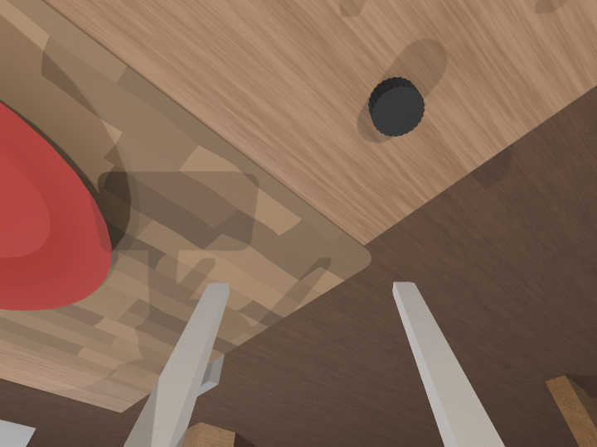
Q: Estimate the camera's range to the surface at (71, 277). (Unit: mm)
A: 203
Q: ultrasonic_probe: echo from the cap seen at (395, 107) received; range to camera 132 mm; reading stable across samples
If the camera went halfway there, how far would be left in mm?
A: 66
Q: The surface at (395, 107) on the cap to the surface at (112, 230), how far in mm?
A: 167
